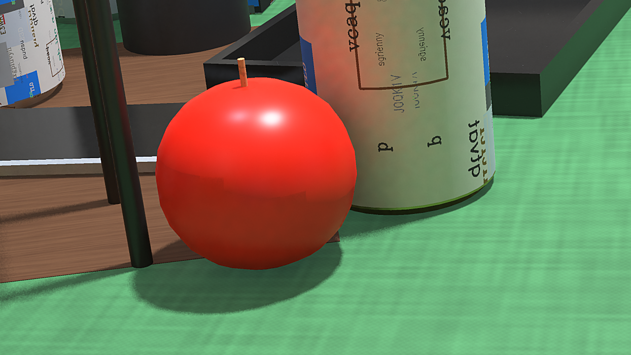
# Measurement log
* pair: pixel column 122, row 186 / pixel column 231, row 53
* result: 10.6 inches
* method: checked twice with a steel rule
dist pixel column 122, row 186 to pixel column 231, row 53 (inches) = 10.6
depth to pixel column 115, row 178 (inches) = 30.3
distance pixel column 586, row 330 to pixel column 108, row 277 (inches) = 9.4
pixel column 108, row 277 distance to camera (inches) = 27.1
